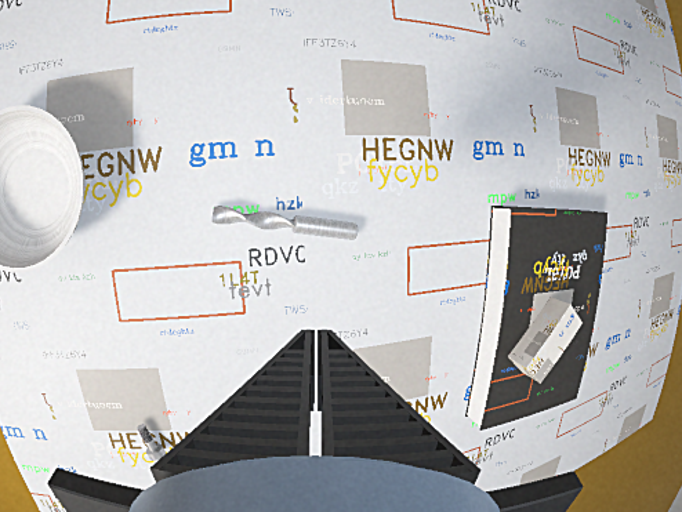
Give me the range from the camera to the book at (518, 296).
300 mm.
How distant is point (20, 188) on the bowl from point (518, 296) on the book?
397 mm.
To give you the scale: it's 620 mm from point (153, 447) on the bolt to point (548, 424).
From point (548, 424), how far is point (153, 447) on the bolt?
620 mm.
